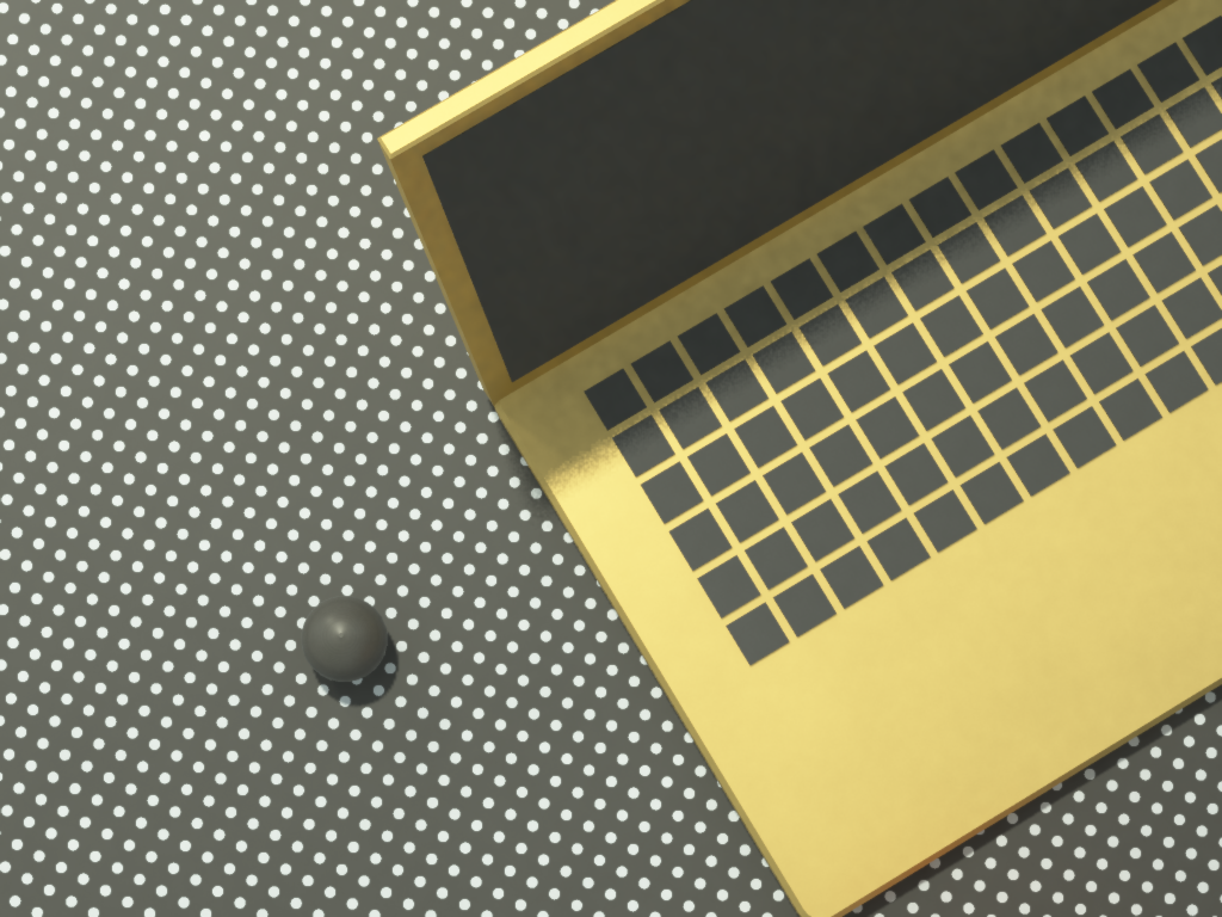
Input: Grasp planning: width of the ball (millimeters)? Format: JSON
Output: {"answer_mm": 29}
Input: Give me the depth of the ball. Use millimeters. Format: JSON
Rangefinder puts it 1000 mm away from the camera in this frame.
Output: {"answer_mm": 1000}
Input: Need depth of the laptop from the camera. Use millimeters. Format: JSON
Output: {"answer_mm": 1030}
